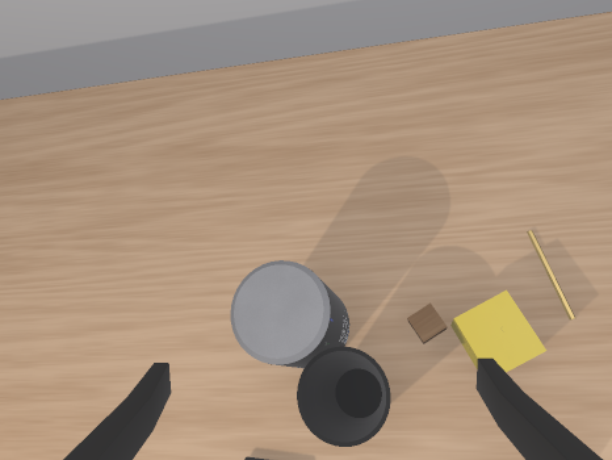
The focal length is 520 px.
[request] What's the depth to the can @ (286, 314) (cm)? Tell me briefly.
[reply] 37.1 cm or so.
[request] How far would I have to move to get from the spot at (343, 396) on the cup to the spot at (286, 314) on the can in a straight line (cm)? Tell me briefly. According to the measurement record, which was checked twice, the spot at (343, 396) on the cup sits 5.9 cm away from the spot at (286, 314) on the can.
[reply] I get 5.9 cm.
